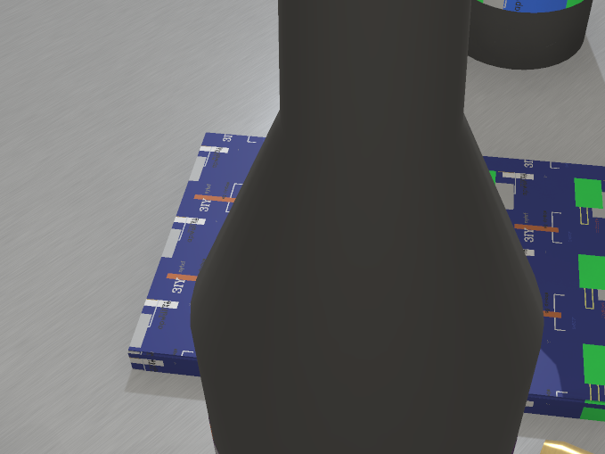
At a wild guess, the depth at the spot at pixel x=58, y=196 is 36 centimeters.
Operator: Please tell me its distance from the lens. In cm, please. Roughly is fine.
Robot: 50
